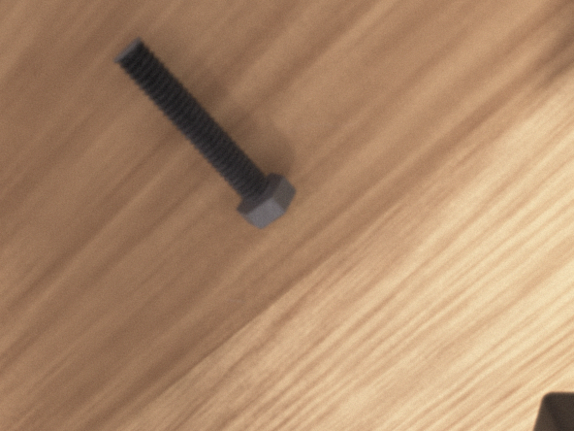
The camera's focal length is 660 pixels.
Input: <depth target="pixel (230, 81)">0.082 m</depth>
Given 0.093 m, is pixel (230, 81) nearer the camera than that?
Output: Yes.
